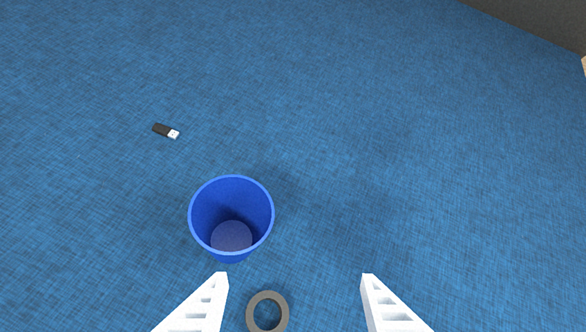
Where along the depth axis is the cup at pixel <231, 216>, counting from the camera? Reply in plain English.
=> 0.36 m, roughly.
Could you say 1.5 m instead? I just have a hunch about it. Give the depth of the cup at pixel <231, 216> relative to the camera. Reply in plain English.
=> Roughly 0.36 m from the viewpoint.
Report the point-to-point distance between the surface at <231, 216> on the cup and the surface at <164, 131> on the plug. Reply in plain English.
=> It's about 0.166 m.
